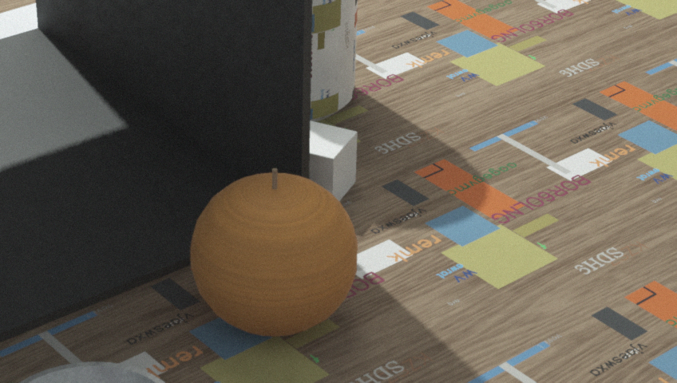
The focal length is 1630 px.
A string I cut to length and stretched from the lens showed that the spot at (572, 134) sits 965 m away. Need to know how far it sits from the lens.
About 965 mm, going by the photo. Is 965 m a typo?

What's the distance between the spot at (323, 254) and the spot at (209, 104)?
191 mm.

